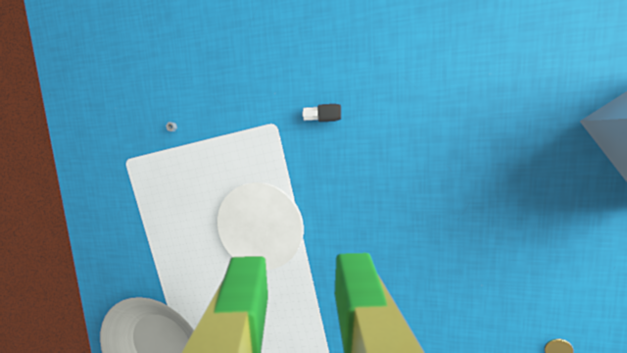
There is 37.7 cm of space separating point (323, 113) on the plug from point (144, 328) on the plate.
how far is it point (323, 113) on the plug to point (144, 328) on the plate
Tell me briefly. According to the information above, 37.7 cm.
